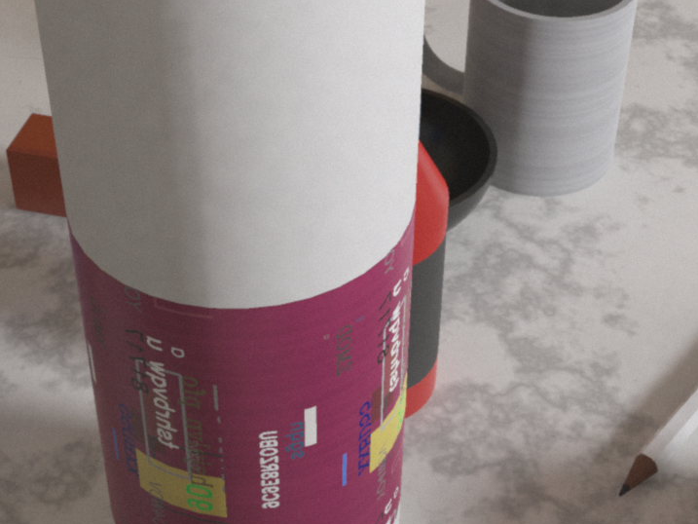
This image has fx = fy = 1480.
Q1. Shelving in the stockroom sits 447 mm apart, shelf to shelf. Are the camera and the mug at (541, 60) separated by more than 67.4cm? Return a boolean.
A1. false

